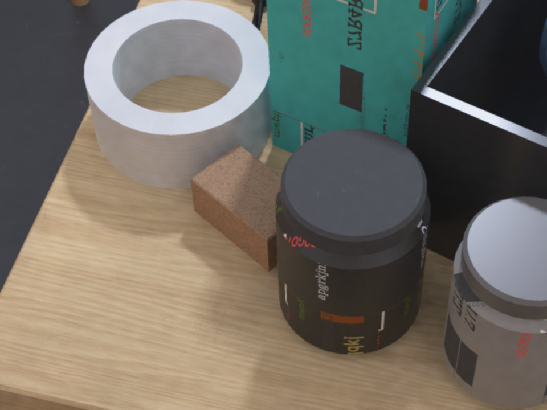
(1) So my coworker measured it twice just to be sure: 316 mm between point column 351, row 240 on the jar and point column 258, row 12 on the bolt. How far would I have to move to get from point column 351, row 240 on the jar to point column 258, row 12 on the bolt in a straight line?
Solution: 316 mm
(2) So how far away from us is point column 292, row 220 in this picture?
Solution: 712 mm
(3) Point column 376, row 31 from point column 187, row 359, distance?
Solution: 228 mm
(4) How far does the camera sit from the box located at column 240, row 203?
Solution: 819 mm
